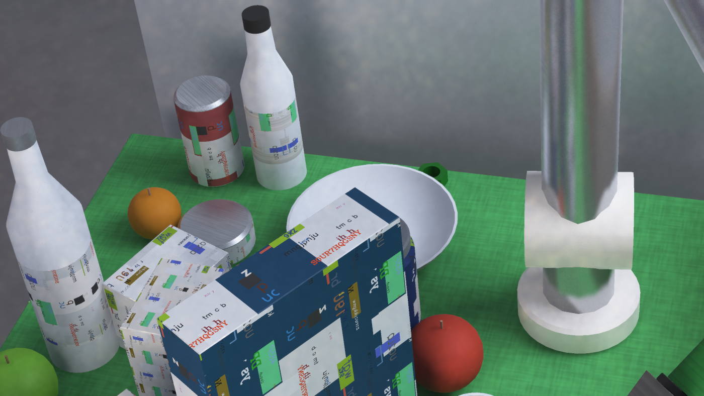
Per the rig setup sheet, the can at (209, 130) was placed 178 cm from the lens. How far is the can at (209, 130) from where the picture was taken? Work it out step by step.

Distance from the camera = 178.0 cm (as stated)
So the depth is 178.0 cm.
